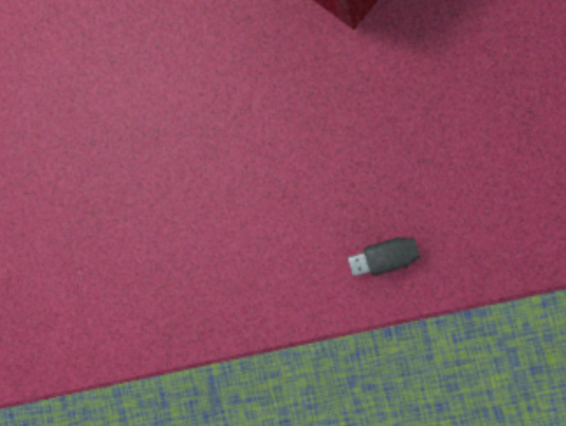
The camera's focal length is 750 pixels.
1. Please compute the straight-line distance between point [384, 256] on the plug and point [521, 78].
About 88 mm.
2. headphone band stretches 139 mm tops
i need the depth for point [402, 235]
About 314 mm.
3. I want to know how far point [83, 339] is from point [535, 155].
About 206 mm.
